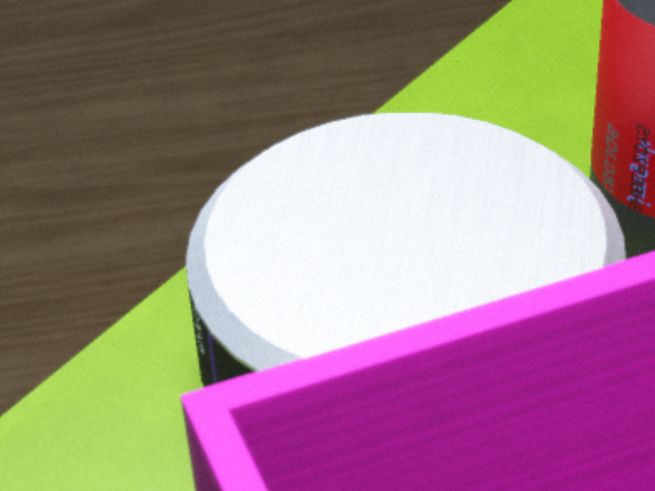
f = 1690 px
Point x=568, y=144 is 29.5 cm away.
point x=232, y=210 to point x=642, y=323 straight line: 8 cm
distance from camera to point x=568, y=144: 29.5 cm
